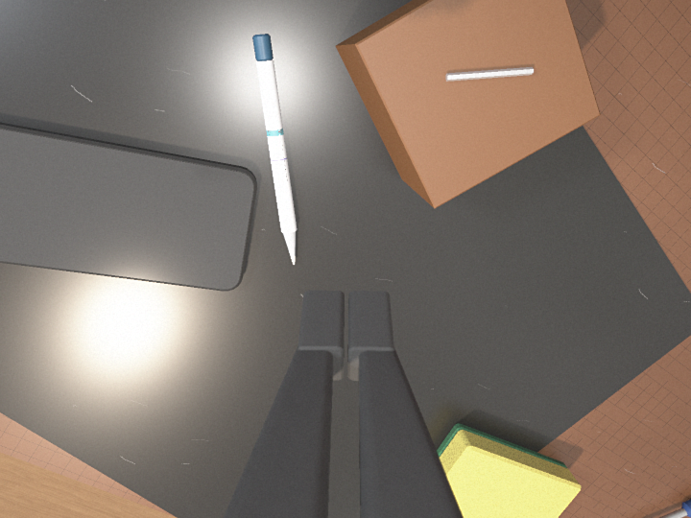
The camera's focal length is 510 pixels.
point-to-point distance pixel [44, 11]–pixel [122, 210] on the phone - 9.9 cm.
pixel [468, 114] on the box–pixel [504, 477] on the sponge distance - 26.7 cm.
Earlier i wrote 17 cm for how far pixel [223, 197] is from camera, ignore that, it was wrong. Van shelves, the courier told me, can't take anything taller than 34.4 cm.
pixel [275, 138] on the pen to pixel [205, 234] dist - 6.6 cm.
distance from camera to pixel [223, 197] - 27.9 cm.
